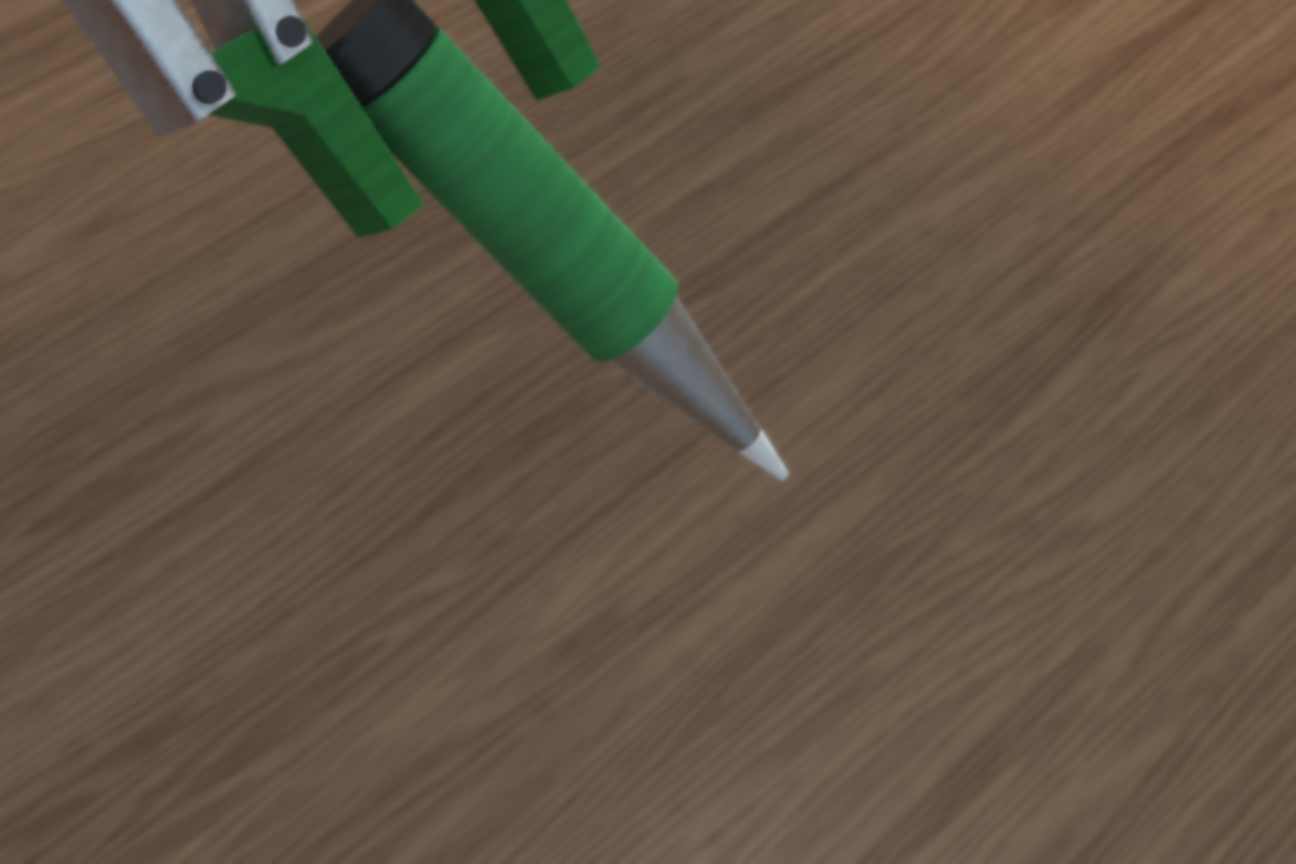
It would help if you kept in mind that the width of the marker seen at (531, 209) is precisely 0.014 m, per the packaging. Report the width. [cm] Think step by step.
True span: about 1.4 cm, as given
So the width is 1.4 cm.
